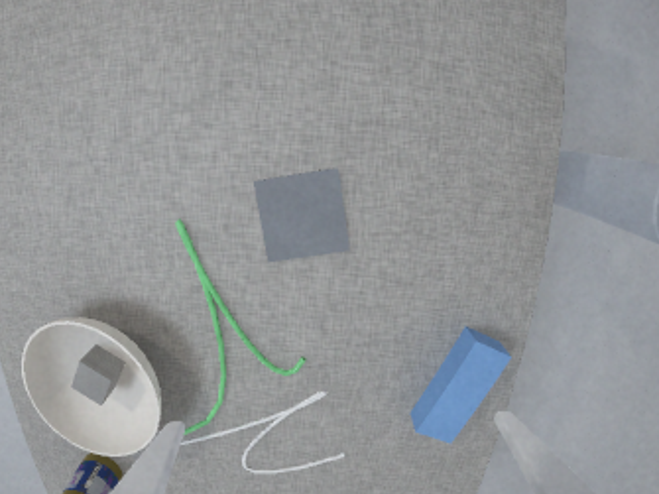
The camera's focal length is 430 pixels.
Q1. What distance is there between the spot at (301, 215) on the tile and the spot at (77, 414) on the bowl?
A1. ~333 mm

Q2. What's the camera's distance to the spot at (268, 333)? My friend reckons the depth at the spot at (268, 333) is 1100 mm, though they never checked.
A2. The spot at (268, 333) sits about 400 mm away.

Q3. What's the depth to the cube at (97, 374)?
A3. About 363 mm from the camera.

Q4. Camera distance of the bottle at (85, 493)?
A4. About 373 mm.

